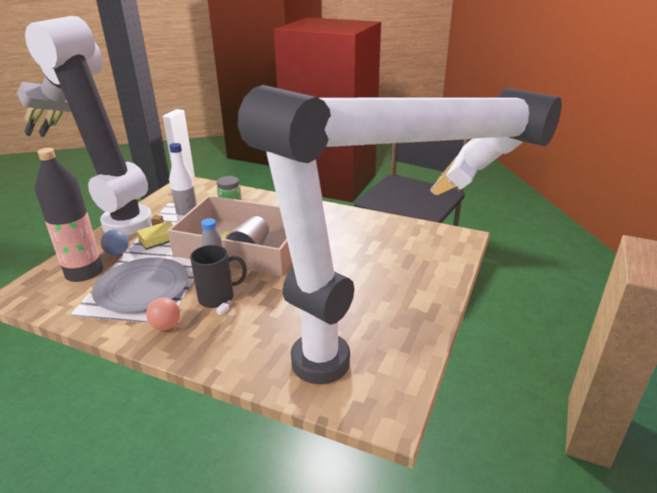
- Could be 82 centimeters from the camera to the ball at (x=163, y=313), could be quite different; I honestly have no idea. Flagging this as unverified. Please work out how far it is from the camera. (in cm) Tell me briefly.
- 104.2 centimeters.
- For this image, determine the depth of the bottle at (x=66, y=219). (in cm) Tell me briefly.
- 114.8 centimeters or so.
